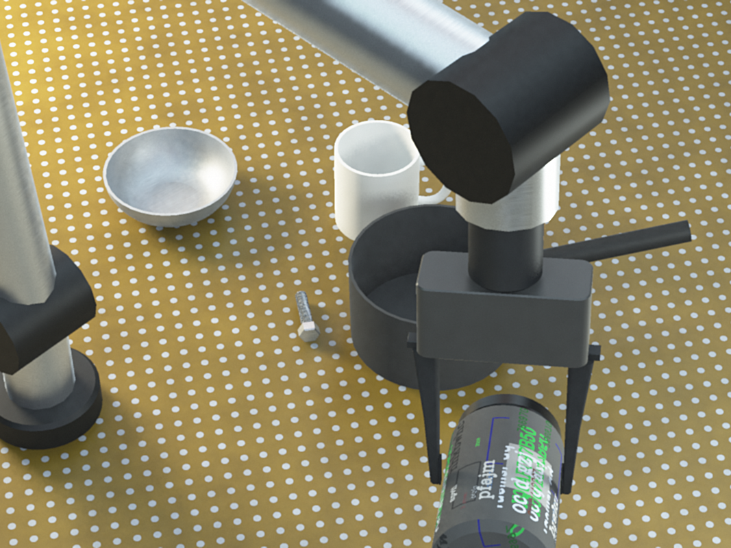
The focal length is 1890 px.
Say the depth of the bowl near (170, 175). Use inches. 81.6 in
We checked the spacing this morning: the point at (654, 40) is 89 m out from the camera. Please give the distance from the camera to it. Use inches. That 89 m doesn't fit this picture. I'd estimate 88.7 in.
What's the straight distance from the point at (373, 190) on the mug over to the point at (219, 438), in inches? 12.4 in
